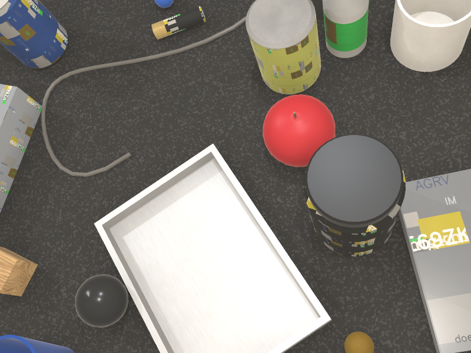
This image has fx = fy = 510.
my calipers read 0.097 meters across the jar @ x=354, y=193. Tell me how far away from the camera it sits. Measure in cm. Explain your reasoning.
True span = 9.7 cm (as stated)
Endpoints: (303, 176), (399, 210)
Apparent span = √((399 - 303)² + (210 - 176)²) = 102 px
Depth = focal length · true span / apparent span = 510 · 9.7 / 102 = 48.5 cm
